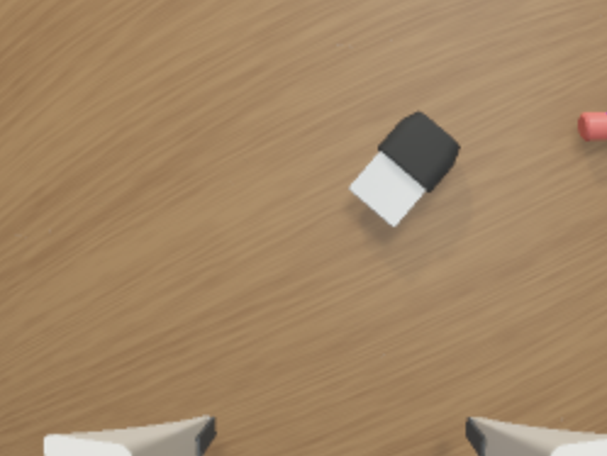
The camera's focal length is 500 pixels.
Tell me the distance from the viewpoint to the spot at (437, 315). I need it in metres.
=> approx. 0.169 m
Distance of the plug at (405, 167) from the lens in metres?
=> approx. 0.157 m
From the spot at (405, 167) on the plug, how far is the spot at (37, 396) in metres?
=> approx. 0.186 m
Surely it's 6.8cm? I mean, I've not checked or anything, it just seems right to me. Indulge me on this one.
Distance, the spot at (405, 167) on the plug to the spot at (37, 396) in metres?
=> approx. 0.186 m
